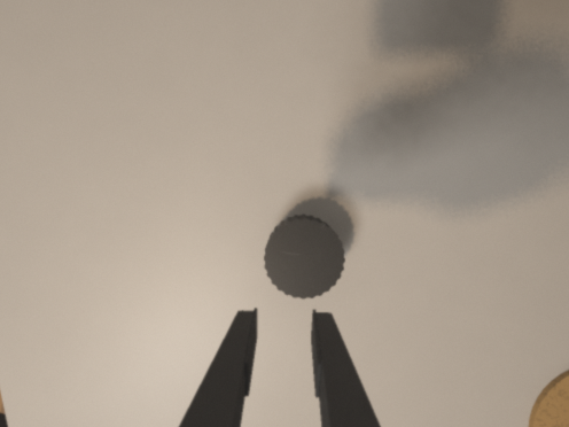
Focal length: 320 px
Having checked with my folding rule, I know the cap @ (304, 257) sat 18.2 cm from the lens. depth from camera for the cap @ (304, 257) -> 18.2 cm
